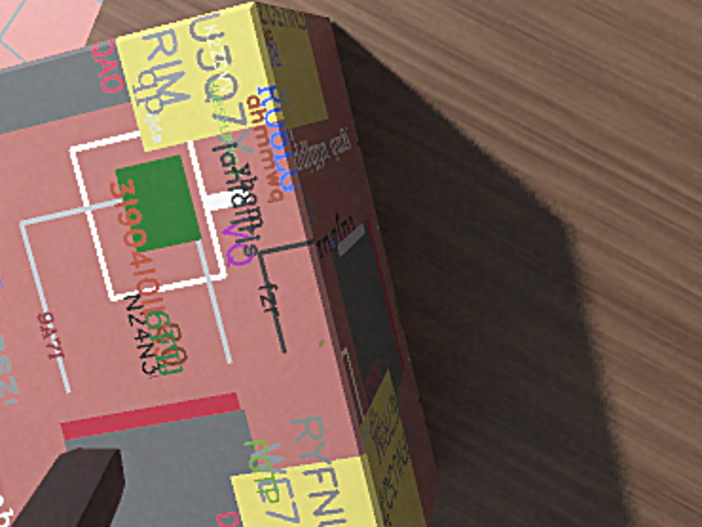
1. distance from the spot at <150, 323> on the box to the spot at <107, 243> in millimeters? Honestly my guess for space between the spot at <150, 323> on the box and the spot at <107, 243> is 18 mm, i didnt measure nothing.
I get 13 mm.
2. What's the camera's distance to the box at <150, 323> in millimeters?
The box at <150, 323> sits about 133 mm away.
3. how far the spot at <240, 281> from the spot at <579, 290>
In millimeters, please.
My estimate is 68 mm.
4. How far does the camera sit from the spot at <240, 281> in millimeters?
Its depth is about 129 mm.
